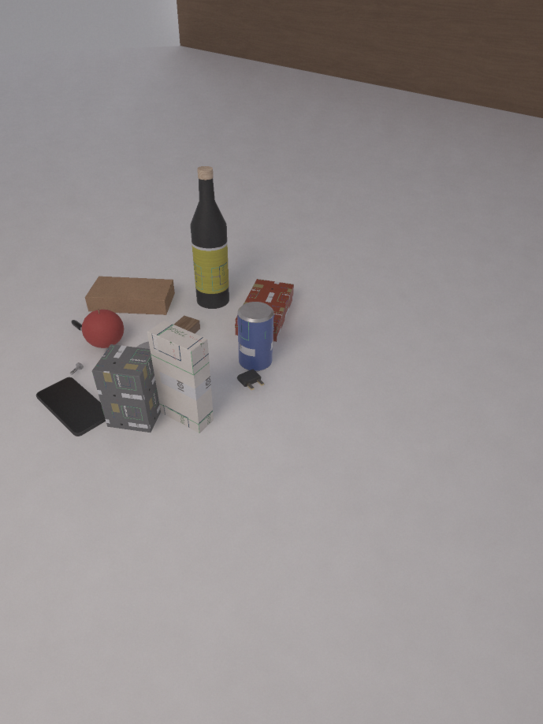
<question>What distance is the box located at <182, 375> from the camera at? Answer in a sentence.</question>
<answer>The camera is 71.9 centimeters from the box located at <182, 375>.</answer>
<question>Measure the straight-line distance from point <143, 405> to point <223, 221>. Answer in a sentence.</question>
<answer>They're about 43.8 centimeters apart.</answer>
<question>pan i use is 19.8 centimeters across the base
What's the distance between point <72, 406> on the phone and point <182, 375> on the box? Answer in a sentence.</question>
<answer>I'd say 23.3 centimeters.</answer>
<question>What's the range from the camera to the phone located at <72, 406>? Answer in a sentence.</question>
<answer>It's roughly 81.5 centimeters from the lens.</answer>
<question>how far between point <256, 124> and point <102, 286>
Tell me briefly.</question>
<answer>Straight line: 175.9 centimeters.</answer>
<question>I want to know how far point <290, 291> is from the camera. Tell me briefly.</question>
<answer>Estimated at 106.8 centimeters.</answer>
